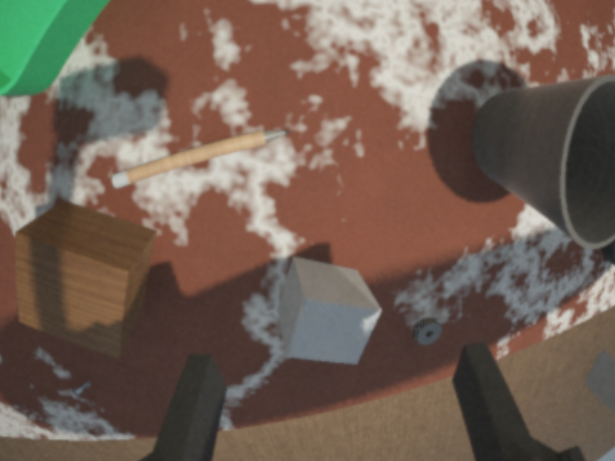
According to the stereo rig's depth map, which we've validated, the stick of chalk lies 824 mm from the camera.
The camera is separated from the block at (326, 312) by 160 mm.
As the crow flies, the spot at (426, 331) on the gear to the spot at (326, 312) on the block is 108 mm.
